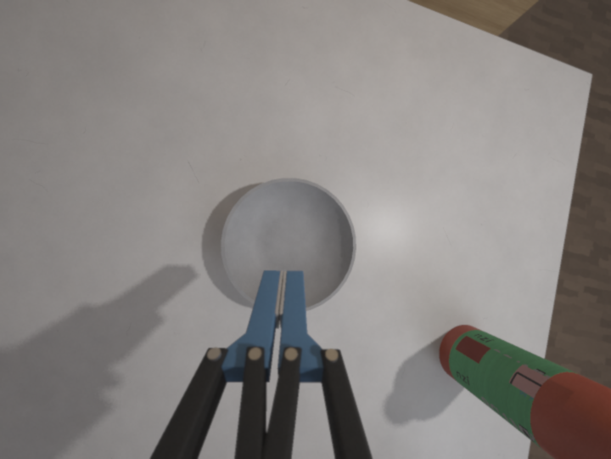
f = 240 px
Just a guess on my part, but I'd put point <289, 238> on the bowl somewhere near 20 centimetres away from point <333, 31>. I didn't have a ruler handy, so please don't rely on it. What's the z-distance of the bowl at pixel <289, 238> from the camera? Roughly 23.6 centimetres from the viewpoint.
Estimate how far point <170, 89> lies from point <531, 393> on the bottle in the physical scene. Approximately 39.3 centimetres.
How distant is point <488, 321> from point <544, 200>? About 16.3 centimetres, straight-line.
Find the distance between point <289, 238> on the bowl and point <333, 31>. Roughly 22.4 centimetres.
